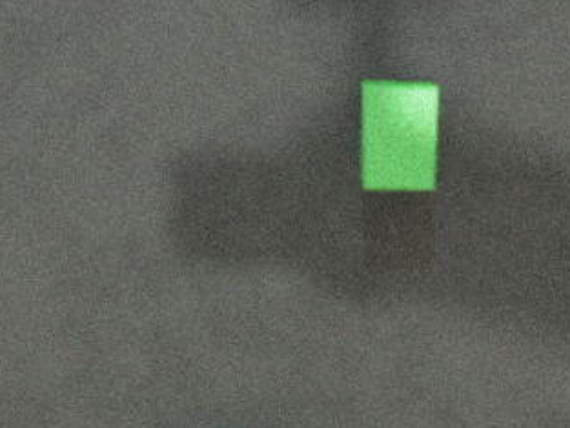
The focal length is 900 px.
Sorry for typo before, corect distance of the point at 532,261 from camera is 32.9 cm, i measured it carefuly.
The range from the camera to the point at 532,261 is 32.9 cm.
